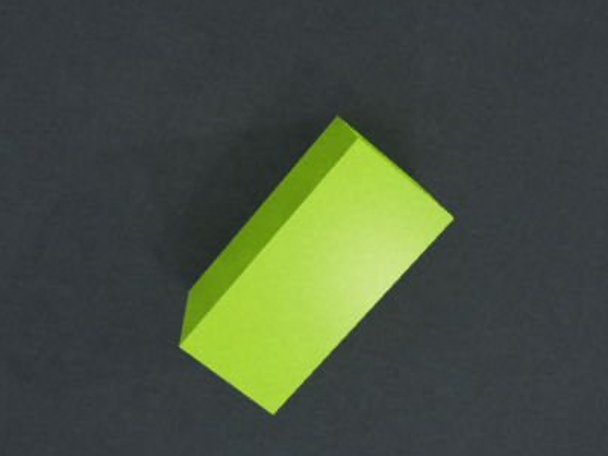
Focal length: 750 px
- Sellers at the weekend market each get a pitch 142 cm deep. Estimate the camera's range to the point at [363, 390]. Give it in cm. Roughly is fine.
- ~43 cm
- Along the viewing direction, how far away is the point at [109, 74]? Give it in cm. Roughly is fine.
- ~37 cm
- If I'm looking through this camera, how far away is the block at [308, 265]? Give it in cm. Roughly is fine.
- ~33 cm
